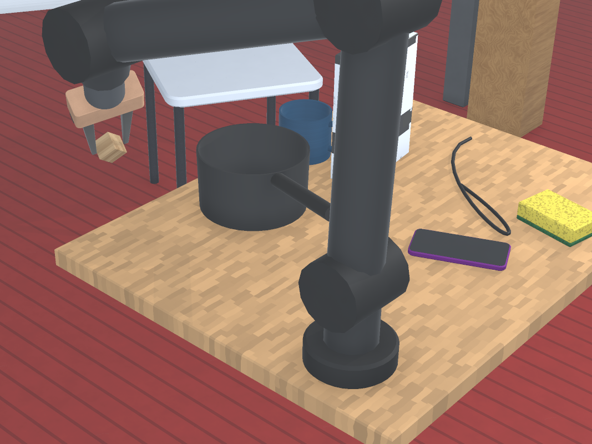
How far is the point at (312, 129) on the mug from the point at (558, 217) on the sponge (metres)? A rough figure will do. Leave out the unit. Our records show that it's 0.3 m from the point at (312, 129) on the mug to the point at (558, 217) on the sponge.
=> 0.3
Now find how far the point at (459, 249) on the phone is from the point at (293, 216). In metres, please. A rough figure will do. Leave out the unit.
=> 0.2
